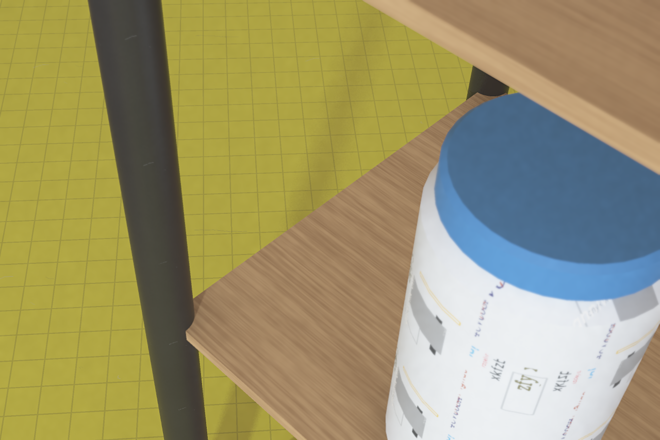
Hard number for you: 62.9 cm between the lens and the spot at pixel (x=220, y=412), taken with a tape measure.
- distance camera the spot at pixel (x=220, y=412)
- Along the camera's viewing axis, the spot at pixel (x=220, y=412) is 62.9 cm out.
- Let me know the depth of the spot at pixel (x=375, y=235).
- The depth at the spot at pixel (x=375, y=235) is 44.4 cm.
